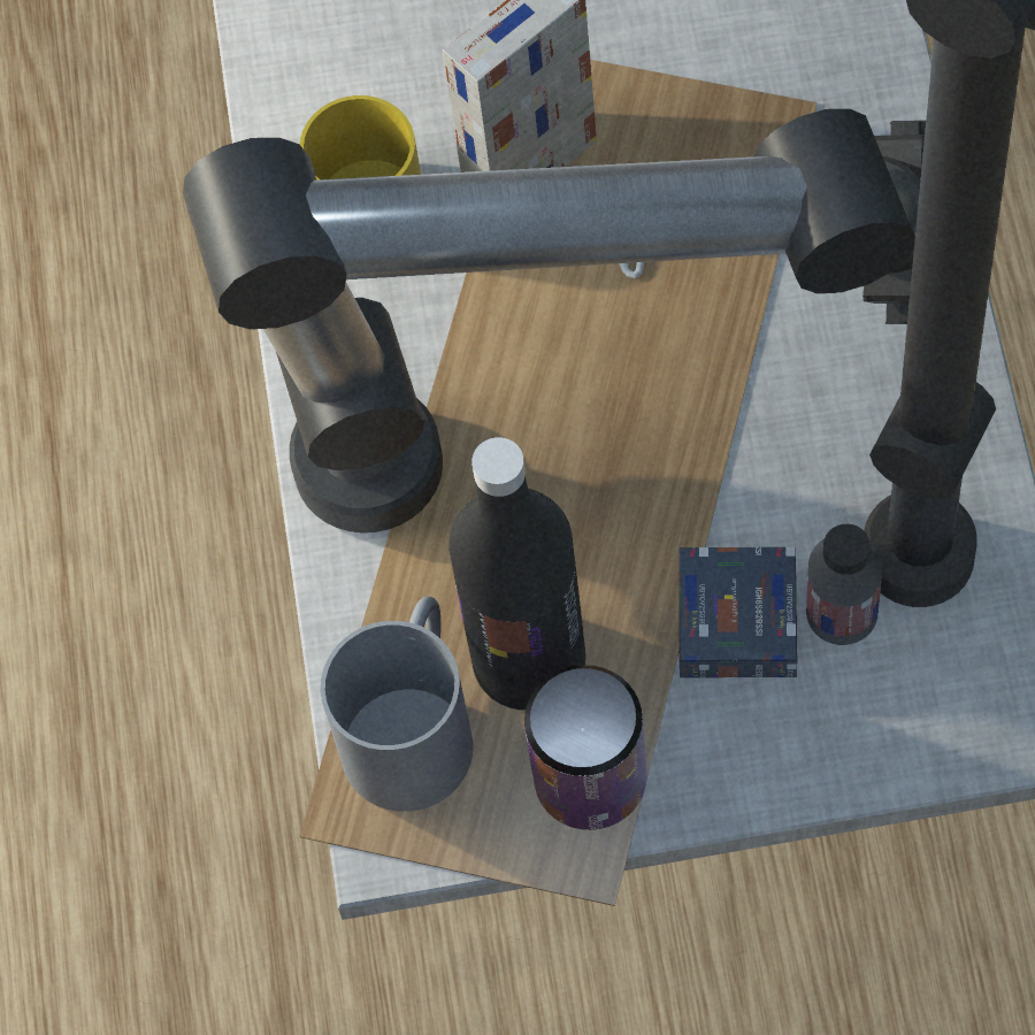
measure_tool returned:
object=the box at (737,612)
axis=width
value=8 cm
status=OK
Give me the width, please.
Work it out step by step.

Actual size = 8.0 cm (given)
There's nothing to calculate: the width is 8.0 cm.
